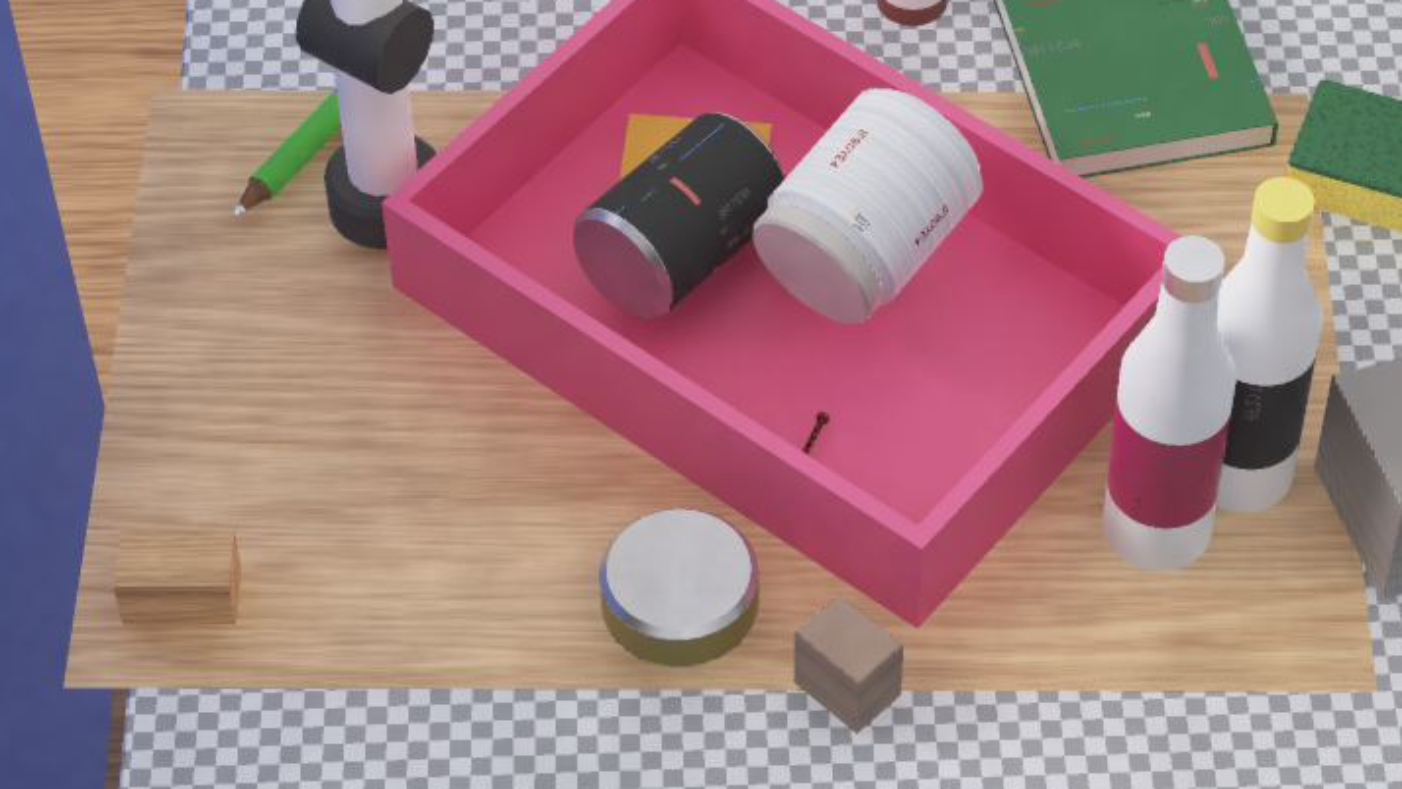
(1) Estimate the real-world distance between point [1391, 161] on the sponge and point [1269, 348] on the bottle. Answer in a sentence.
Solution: They're about 0.9 ft apart.
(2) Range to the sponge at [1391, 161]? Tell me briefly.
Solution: Maybe 7 ft.
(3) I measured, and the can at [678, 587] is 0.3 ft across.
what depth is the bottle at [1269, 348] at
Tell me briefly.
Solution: 6.8 ft.
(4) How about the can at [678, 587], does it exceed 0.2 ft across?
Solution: yes
